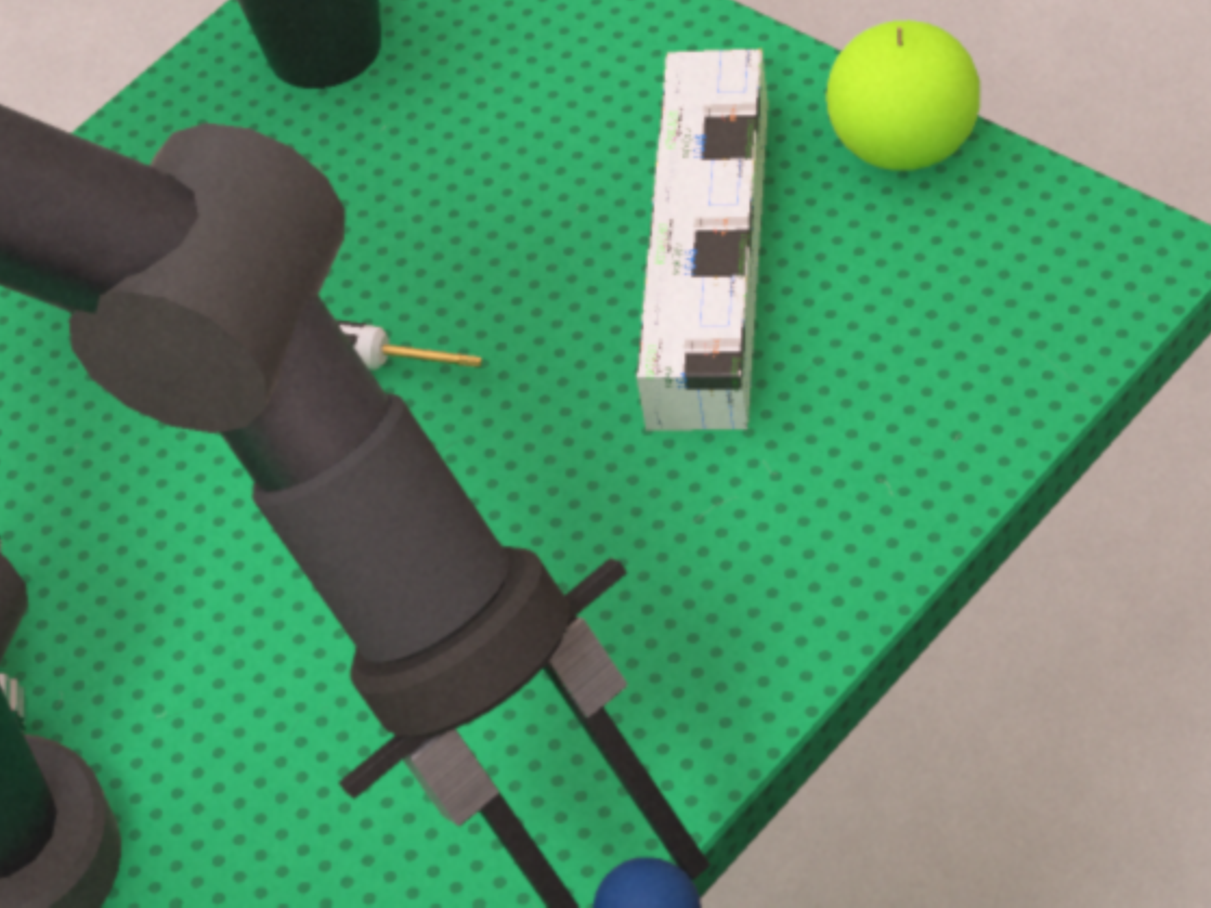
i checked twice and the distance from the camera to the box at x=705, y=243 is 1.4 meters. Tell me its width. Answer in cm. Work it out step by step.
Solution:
Distance ≈ 140.0 cm (from the question)
Edges: (650, 237), (756, 243)
Size in the image = √((756 − 650)² + (243 − 237)²) = 106 px
Focal length ≈ 3050 px
Actual size = distance × size in the image / focal length = 140.0 × 106 / 3050 = 4.9 cm
